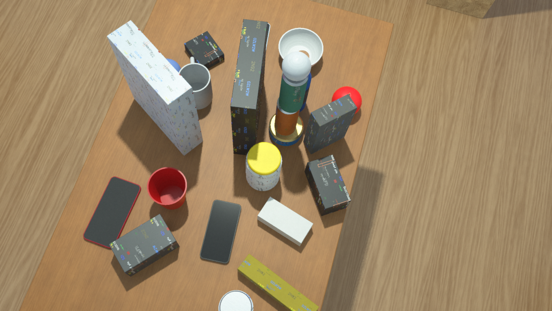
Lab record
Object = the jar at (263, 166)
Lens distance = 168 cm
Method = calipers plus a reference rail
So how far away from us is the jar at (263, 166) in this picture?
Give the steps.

Depth = 168.0 cm (as stated)
Answer: 168.0 cm
